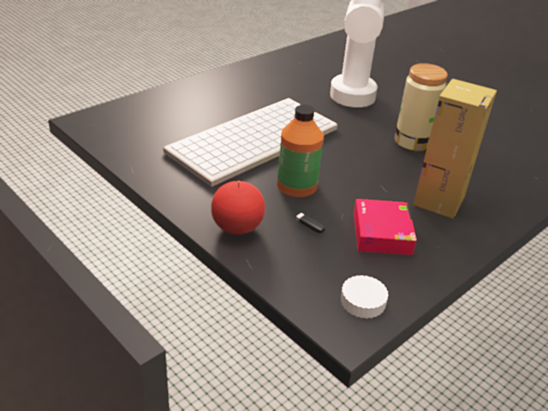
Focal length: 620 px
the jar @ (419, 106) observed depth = 105.5 cm
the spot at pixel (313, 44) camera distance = 149 cm
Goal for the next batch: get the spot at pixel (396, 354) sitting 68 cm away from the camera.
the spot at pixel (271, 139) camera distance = 108.6 cm
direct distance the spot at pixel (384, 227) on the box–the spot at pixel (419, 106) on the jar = 28 cm
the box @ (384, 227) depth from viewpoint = 88.3 cm
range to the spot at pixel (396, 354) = 180.3 cm
